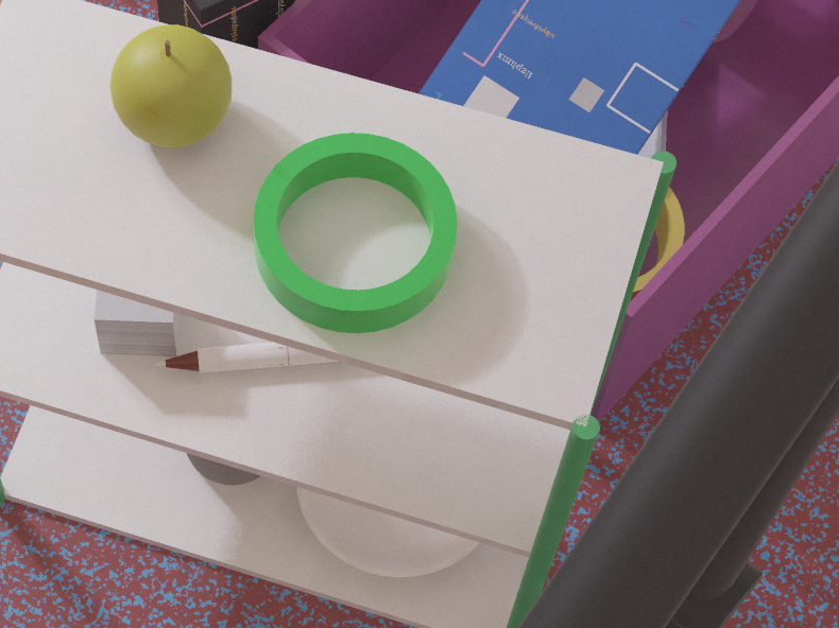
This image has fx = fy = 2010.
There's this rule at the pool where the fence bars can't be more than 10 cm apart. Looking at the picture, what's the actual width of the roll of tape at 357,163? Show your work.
Distance ~ 96.7 cm
Opposite edges: (254, 232), (456, 232)
Size in pixels = 456 - 254 = 202 px
Actual size = distance * size in pixels / focal length = 96.7 * 202 / 2010 = 9.7 cm
